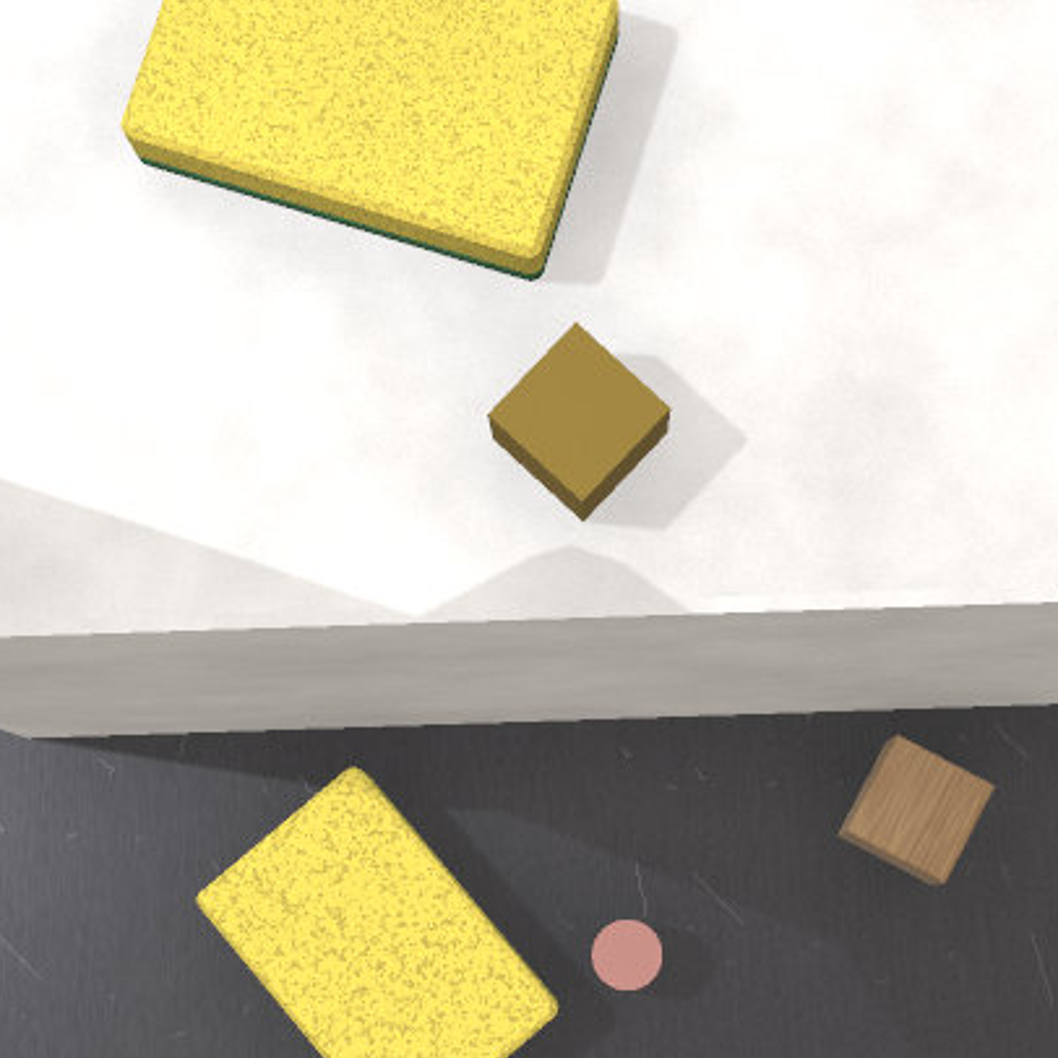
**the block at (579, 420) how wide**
around 33mm

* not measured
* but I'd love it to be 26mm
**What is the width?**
around 33mm

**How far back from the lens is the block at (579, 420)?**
around 599mm

